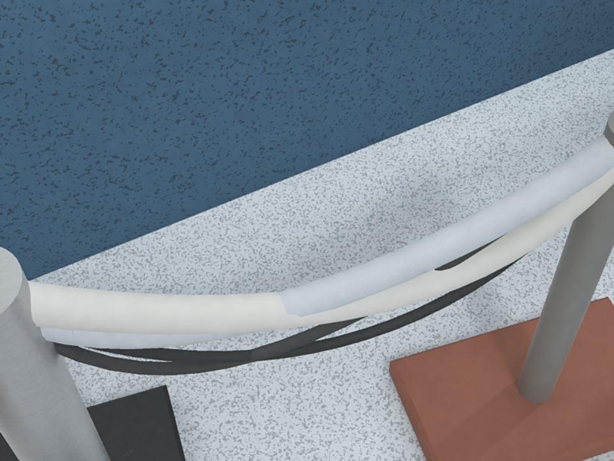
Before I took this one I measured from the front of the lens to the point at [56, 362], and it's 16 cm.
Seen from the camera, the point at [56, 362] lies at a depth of 16 cm.
